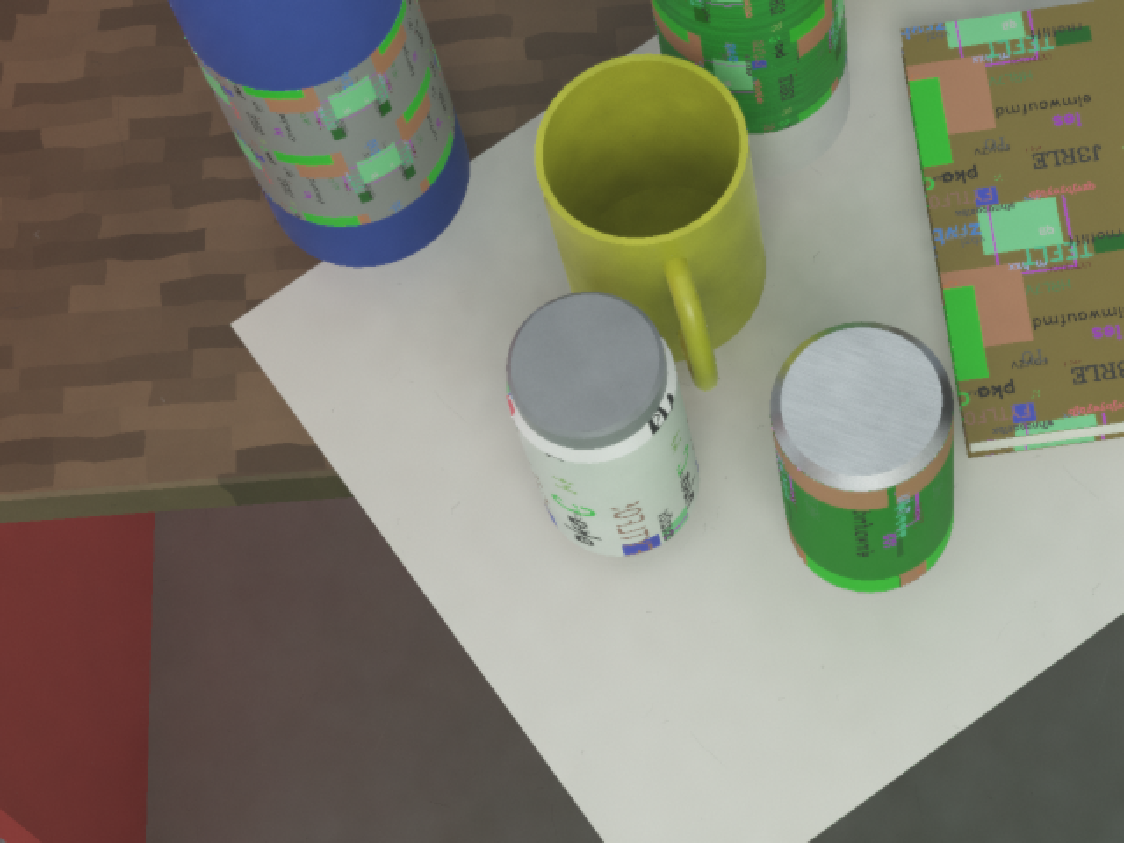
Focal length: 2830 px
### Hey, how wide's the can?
6.4 centimetres

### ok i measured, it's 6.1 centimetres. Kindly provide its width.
6.1 centimetres

